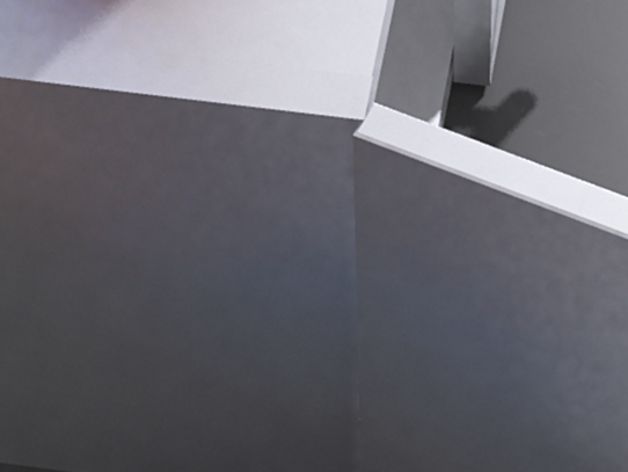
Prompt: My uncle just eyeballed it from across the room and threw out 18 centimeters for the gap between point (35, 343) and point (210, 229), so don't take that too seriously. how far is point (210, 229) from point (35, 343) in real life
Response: They're about 10.1 centimeters apart.

